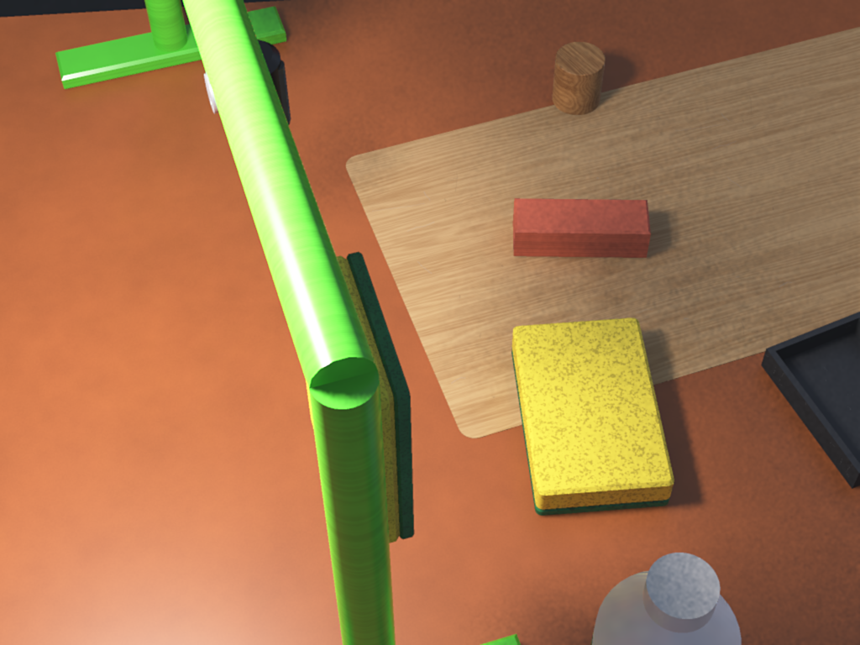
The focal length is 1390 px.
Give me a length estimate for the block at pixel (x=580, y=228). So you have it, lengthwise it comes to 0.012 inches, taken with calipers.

About 3.3 inches, going by the photo. Is 0.012 inches a typo?

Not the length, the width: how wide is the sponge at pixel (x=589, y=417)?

The sponge at pixel (x=589, y=417): about 3 inches.

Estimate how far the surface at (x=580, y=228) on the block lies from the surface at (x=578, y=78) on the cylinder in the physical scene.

About 4.9 inches apart.

